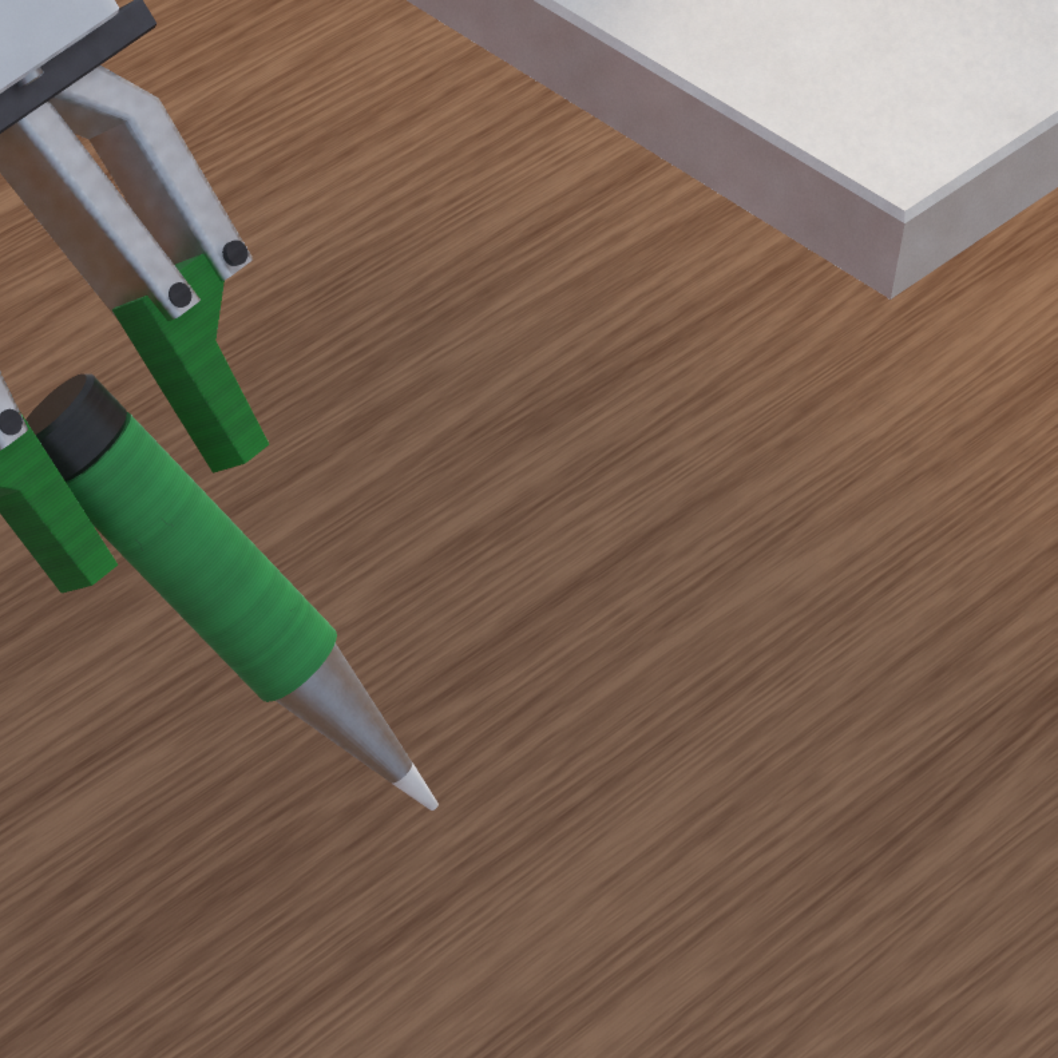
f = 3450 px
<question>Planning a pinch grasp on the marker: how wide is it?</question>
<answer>Approximately 0.7in.</answer>
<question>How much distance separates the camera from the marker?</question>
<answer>Approximately 23.8in.</answer>
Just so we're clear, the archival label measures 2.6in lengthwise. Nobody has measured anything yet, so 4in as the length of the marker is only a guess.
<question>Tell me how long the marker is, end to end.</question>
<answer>Approximately 4.2in.</answer>
